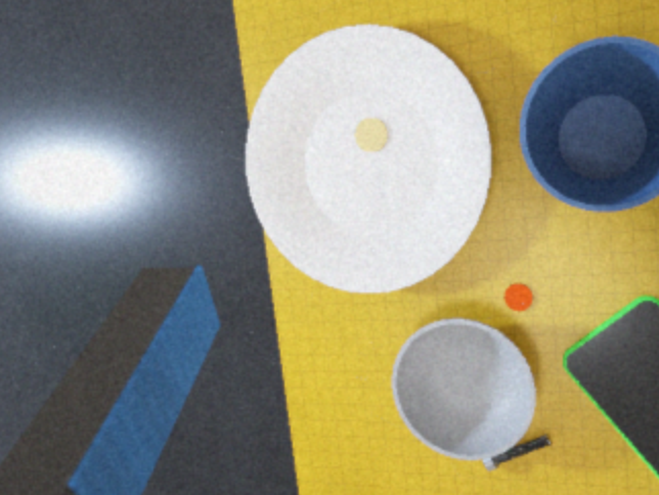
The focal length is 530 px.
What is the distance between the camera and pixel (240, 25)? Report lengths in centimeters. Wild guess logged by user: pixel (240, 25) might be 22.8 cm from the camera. 41.3
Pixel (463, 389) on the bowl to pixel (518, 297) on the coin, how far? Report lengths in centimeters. 7.8
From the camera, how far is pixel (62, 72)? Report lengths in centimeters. 50.3
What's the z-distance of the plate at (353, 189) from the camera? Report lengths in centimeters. 38.4
